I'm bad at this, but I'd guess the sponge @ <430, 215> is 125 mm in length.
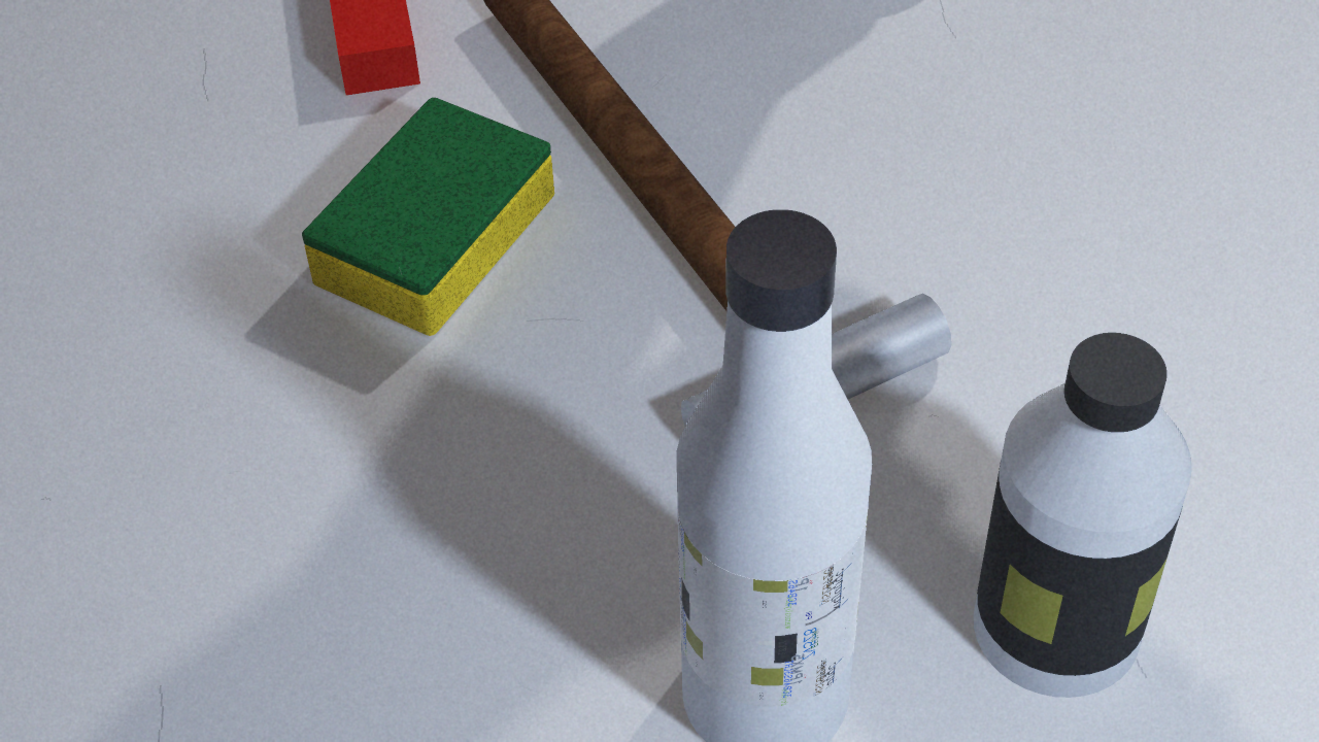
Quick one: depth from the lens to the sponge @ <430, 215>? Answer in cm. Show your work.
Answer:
True size ≈ 10.2 cm
Edges: (353, 301), (504, 125)
Apparent size = √((504 - 353)² + (301 - 125)²) = 232 px
Focal length ≈ 2000 px
Depth = focal length × true size / apparent size = 2000 × 10.2 / 232 = 87.9 cm
